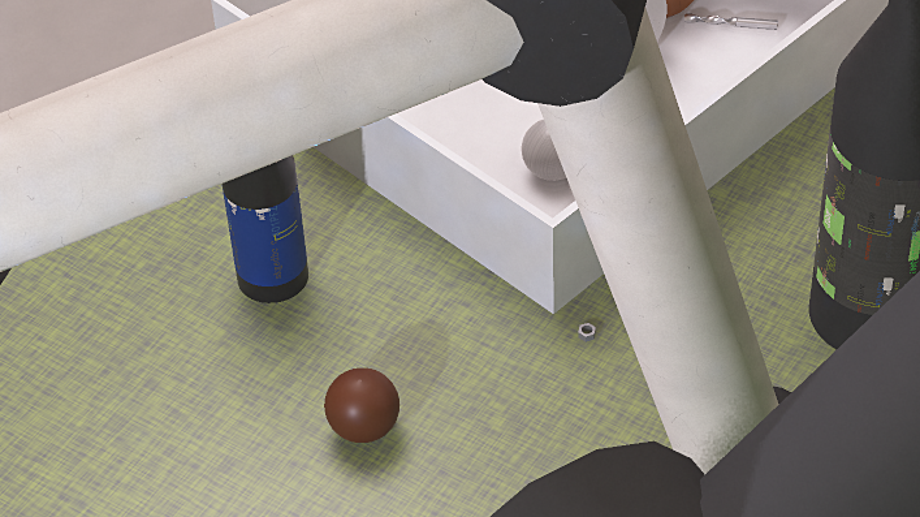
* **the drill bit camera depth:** 59.4 inches
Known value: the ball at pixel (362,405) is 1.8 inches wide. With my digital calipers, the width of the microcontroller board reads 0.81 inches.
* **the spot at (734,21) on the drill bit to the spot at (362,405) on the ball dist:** 18.5 inches
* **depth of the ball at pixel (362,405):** 53.7 inches
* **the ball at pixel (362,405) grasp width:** 1.8 inches
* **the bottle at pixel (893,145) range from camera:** 51.2 inches
